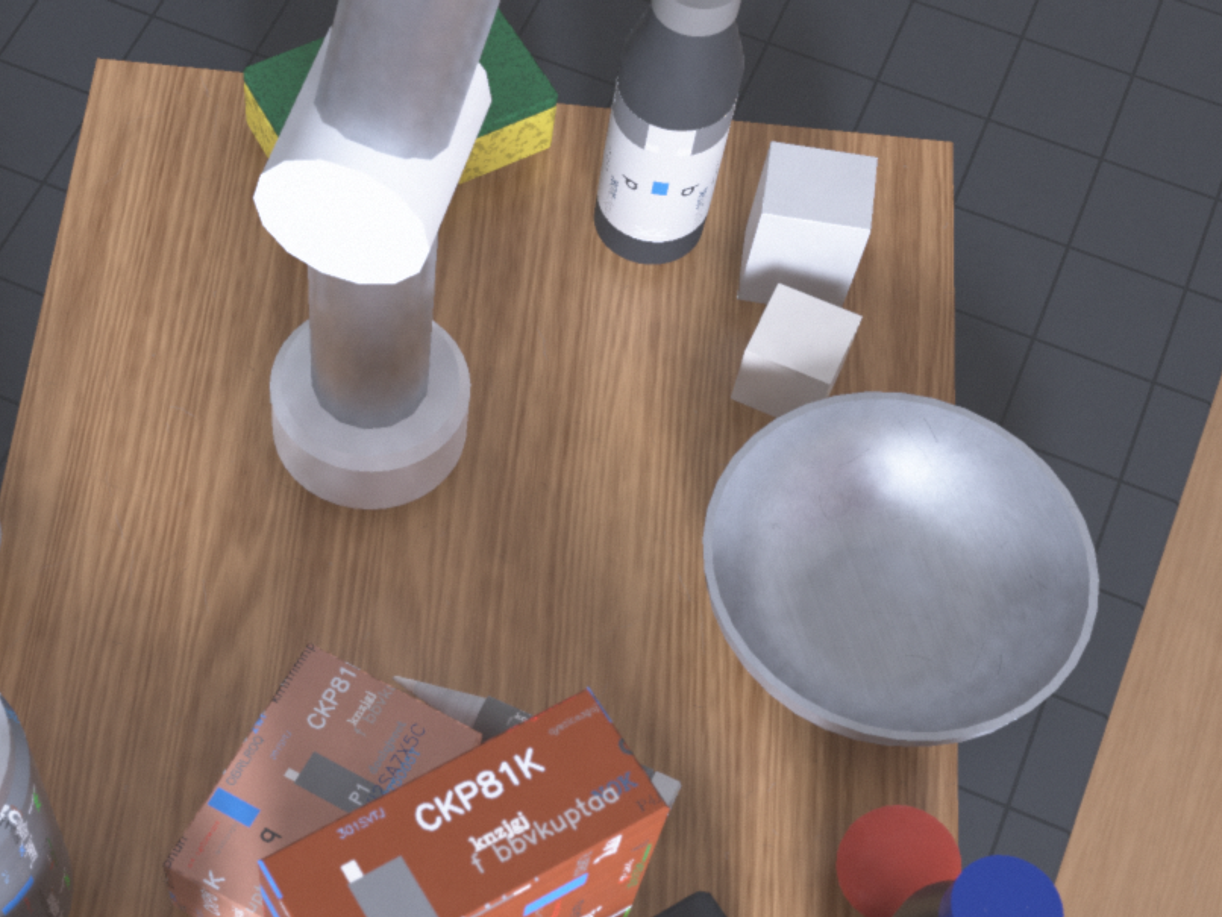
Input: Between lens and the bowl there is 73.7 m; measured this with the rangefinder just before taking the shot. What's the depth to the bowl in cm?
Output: About 73.7 cm, going by the photo. Is 73.7 m a typo?
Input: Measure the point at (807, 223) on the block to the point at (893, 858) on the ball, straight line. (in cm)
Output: 23.9 cm
